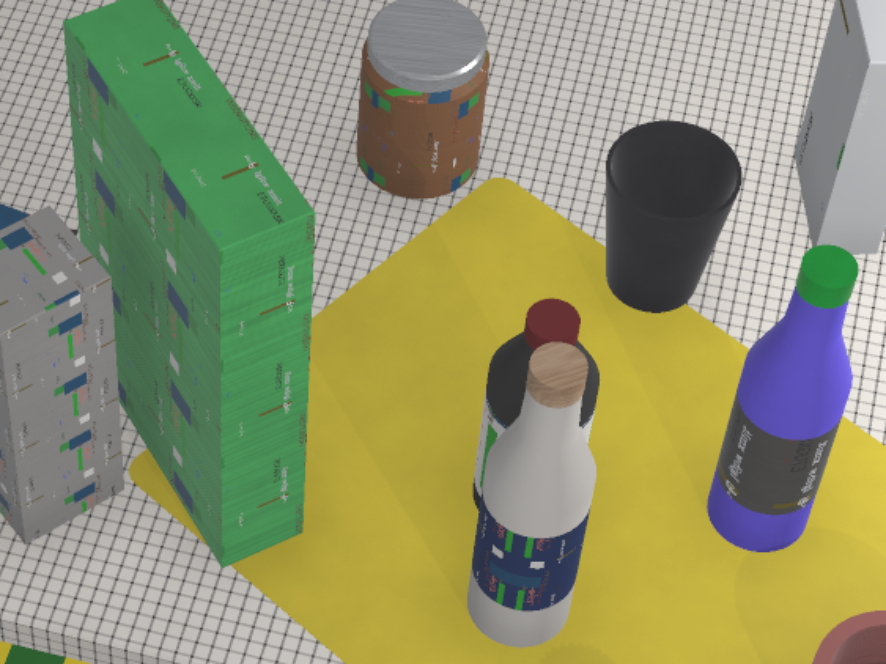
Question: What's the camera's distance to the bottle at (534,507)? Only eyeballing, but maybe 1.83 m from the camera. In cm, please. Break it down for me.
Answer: Actual size ≈ 5.8 cm
Endpoints: (483, 485), (591, 503)
Size in the image = √((591 - 483)² + (503 - 485)²) = 109 px
Focal length ≈ 2500 px
Depth = focal length × actual size / size in the image = 2500 × 5.8 / 109 = 133.0 cm
